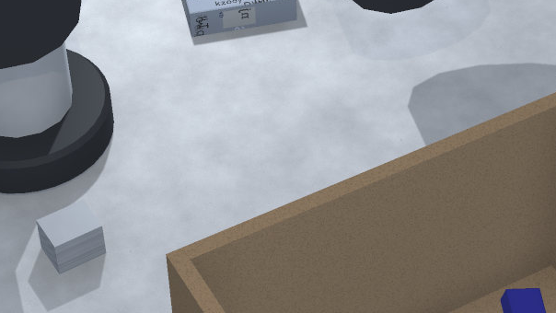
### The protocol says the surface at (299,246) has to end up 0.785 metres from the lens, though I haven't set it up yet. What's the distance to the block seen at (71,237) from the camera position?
1.205 metres, roughly.

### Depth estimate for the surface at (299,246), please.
Around 1.048 metres.

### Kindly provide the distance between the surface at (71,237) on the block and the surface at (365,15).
I get 0.35 metres.

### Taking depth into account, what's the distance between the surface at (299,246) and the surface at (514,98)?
Around 0.352 metres, point to point.

